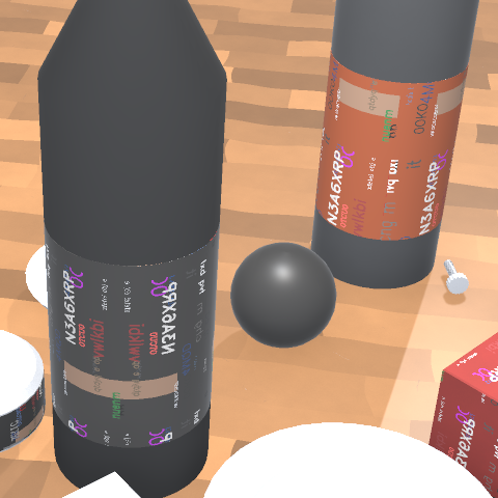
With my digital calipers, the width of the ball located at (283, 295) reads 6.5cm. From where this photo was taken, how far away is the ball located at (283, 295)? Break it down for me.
Actual size = 6.5 cm, as given
Opposite edges: (246, 332), (320, 258)
Apparent size = sqrt((320 - 246)**2 + (332 - 258)**2) = 105 px
Focal length ~ 1190 px
Depth = focal length * actual size / apparent size = 1190 * 6.5 / 105 = 73.7 cm
